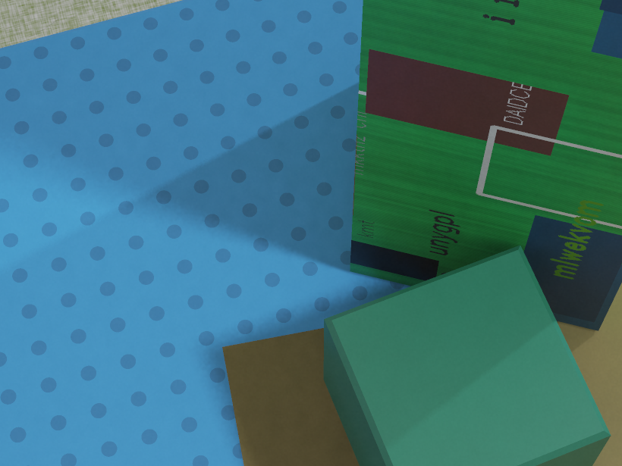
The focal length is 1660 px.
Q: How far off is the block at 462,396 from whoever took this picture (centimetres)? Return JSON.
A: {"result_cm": 39.4}
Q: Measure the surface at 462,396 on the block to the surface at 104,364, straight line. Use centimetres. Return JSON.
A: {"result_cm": 10.9}
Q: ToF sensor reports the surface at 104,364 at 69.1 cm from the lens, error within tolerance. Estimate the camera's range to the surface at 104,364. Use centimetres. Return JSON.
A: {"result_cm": 69.1}
